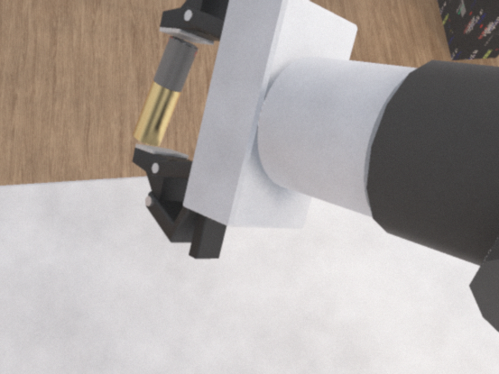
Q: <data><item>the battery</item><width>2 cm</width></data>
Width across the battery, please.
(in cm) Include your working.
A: Actual size ≈ 2.0 cm (as stated)
Answer: 2.0 cm
